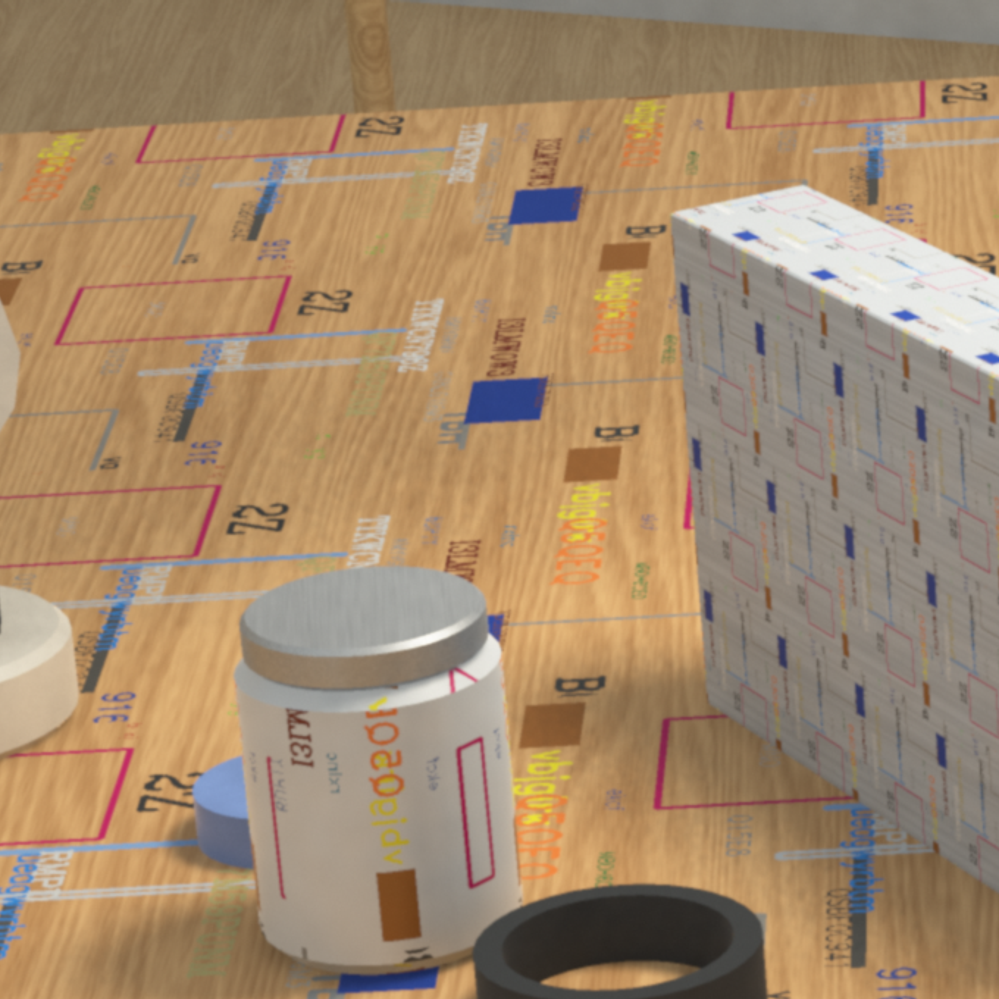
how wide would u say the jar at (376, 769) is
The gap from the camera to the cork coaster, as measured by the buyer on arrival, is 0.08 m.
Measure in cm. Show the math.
Distance ~ 194.5 cm
Edges: (246, 784), (510, 756)
Apparent size = sqrt((510 - 246)**2 + (784 - 756)**2) = 265 px
Focal length ~ 5850 px
Actual size = distance * apparent size / focal length = 194.5 * 265 / 5850 = 8.8 cm
